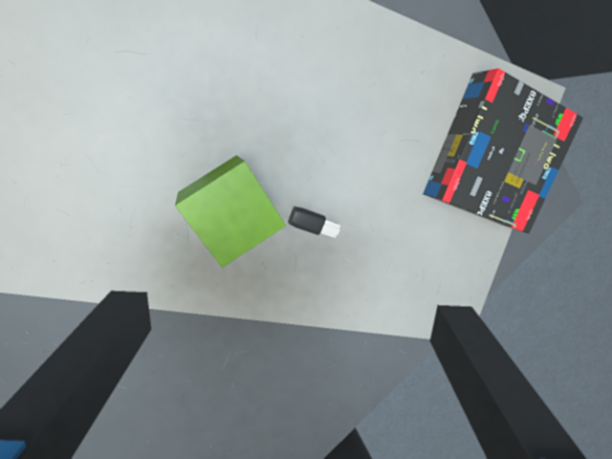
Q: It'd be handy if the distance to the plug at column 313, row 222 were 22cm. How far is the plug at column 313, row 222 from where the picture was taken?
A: 30cm
